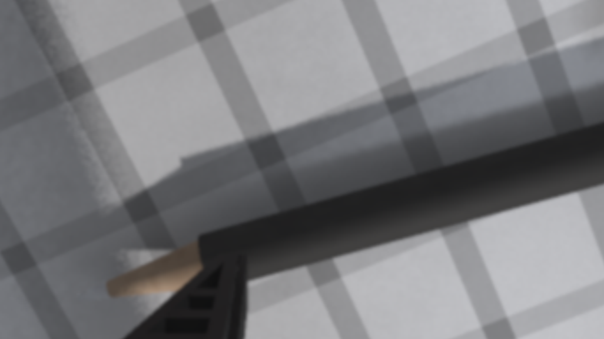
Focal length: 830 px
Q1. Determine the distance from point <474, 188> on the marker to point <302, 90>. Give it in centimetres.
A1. Looks like 3.8 centimetres.

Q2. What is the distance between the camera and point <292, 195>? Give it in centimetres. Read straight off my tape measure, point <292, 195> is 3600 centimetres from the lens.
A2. That 3600 centimetres doesn't fit this picture. I'd estimate 16.9 centimetres.

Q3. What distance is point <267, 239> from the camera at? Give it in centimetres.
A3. Point <267, 239> sits about 16 centimetres away.

